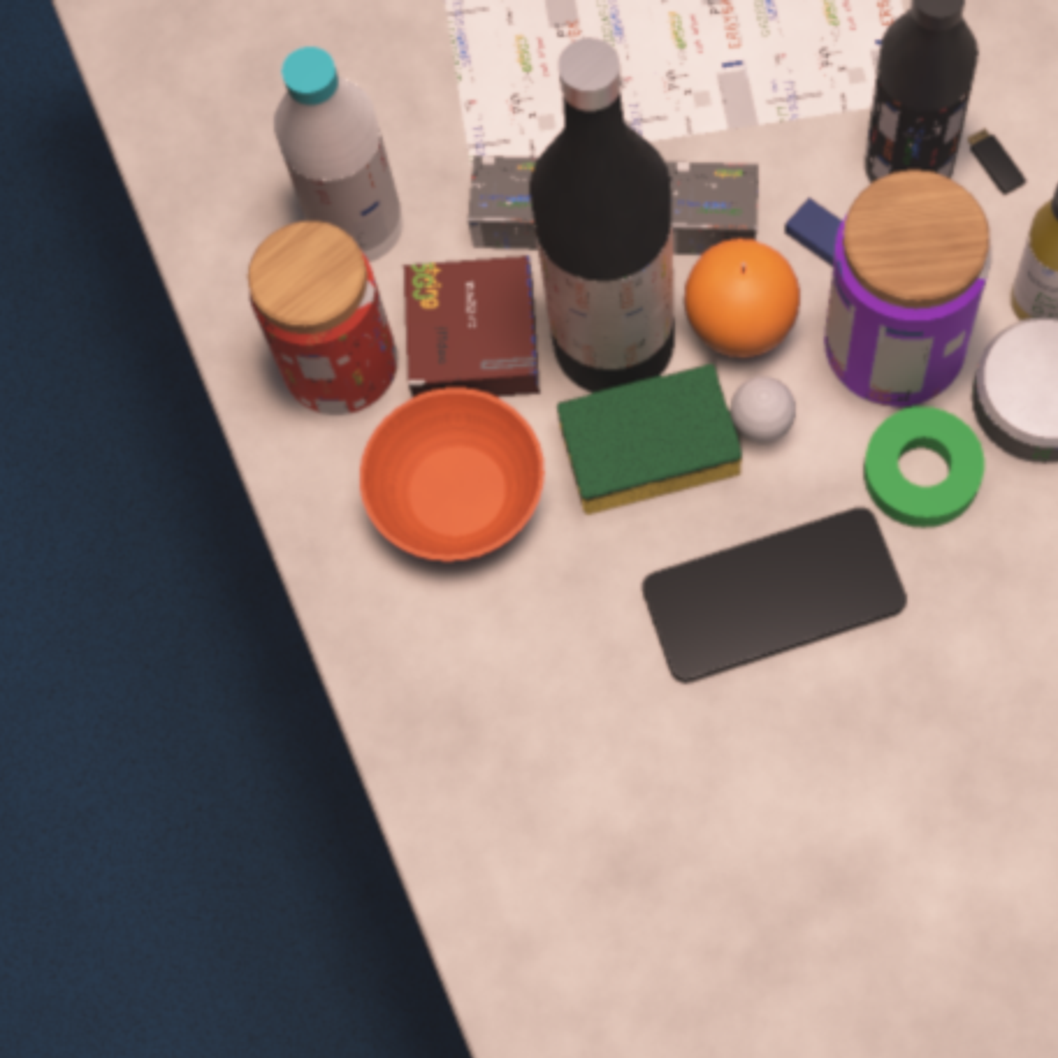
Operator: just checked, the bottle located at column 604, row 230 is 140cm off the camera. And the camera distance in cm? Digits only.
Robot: 140
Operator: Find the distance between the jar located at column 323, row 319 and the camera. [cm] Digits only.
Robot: 148.5
